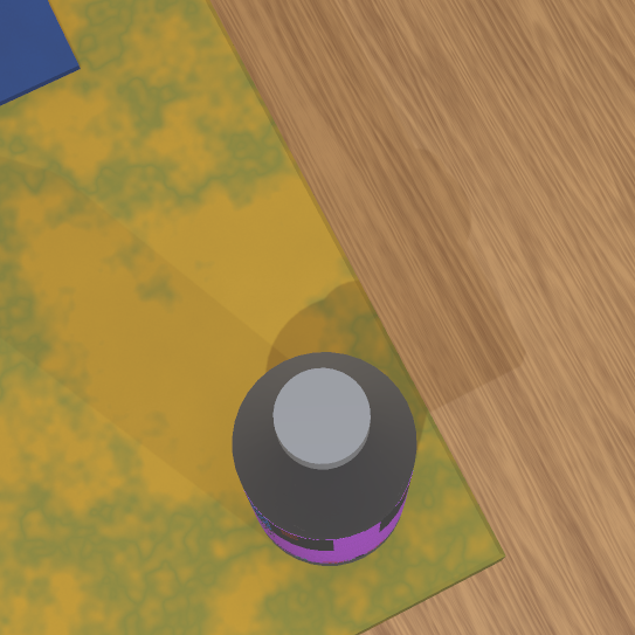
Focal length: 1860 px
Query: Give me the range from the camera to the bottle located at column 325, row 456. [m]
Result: The camera sees the bottle located at column 325, row 456 at a depth of 0.57 m.
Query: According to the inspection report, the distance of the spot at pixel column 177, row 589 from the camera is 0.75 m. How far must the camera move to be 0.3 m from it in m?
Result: Going by the figure you gave, it's 0.45 m.
